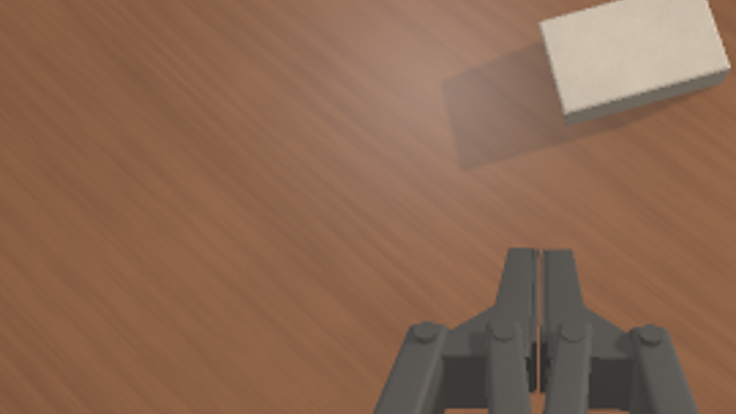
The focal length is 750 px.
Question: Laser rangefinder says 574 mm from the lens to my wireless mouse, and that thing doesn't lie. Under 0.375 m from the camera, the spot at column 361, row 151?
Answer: yes

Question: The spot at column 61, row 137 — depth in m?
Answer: around 0.353 m

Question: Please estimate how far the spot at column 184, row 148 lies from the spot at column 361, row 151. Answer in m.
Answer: around 0.074 m

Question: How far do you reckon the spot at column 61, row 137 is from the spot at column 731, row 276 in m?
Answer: around 0.278 m

